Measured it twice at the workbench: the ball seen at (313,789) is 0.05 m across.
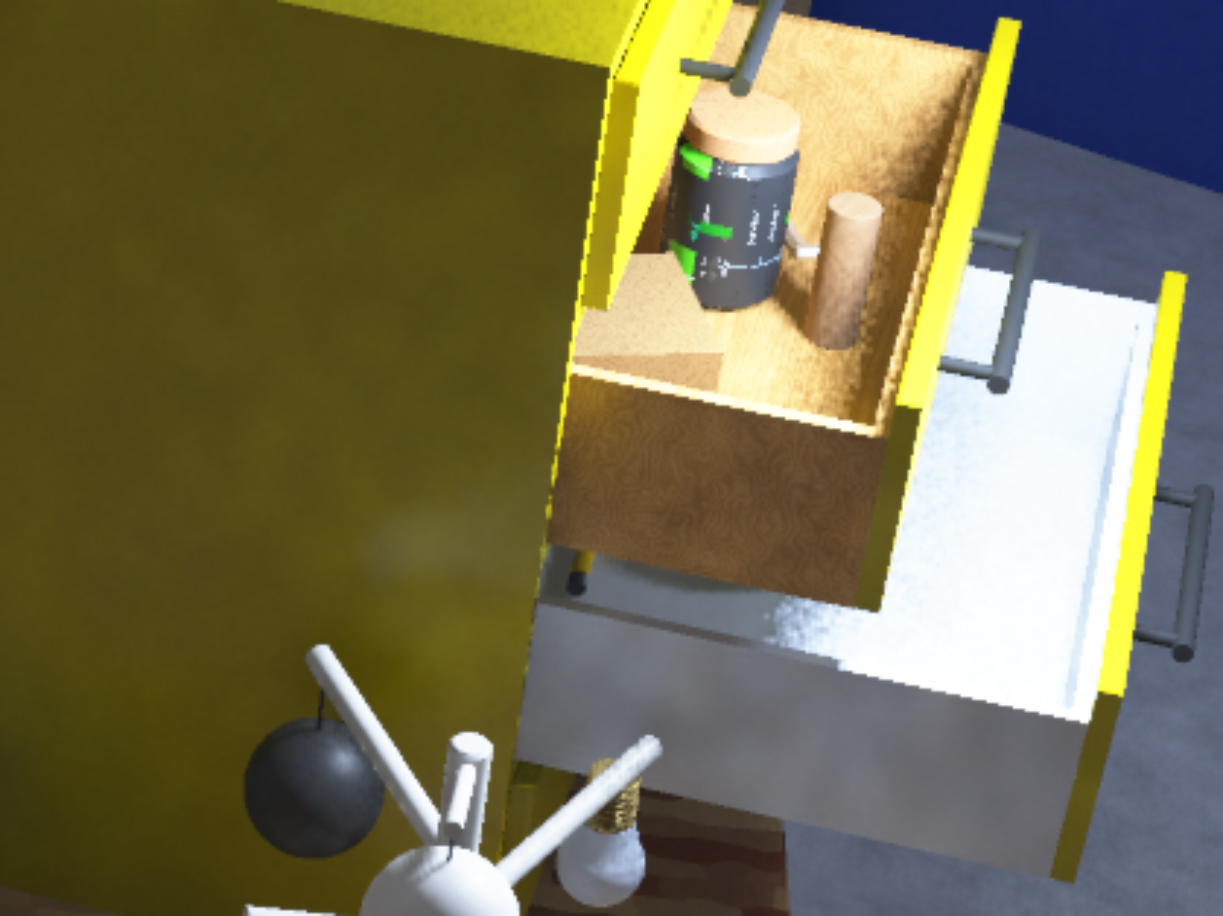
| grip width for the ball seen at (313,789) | 0.05 m |
